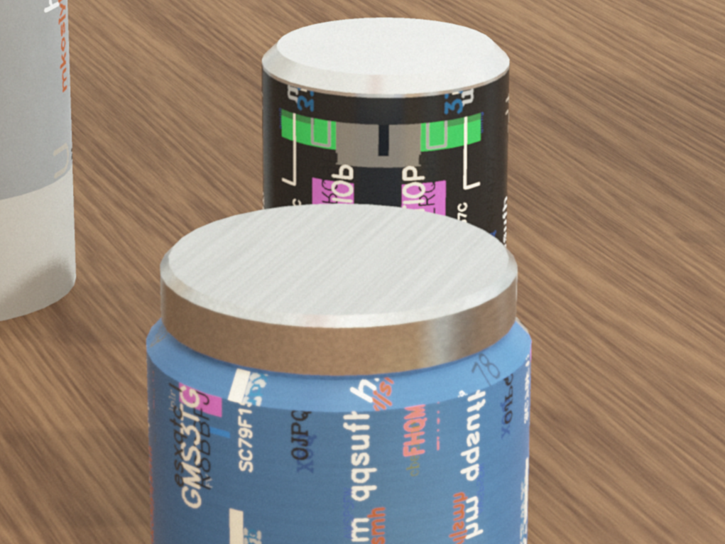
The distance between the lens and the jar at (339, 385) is 0.65m.
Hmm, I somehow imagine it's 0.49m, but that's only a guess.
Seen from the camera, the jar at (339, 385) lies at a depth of 0.65m.
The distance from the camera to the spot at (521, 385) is 0.67m.
